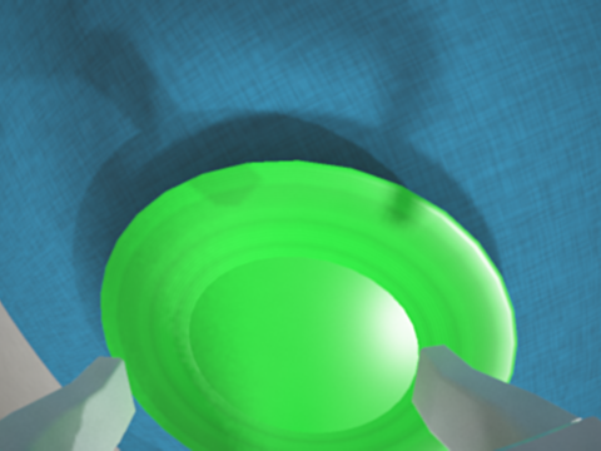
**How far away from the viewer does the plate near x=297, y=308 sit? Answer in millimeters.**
The distance from the camera to the plate near x=297, y=308 is 182 mm.

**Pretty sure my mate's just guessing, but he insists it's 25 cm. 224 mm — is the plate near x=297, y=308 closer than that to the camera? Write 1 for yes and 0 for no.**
1

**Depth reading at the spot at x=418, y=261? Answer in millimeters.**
Relative to the camera, the spot at x=418, y=261 sits at a depth of 152 mm.

